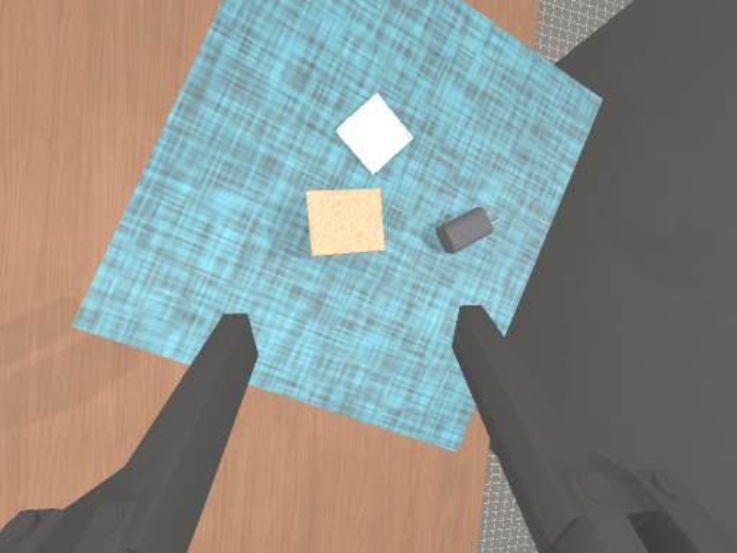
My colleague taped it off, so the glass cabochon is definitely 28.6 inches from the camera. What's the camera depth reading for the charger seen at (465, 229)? 11.5 inches
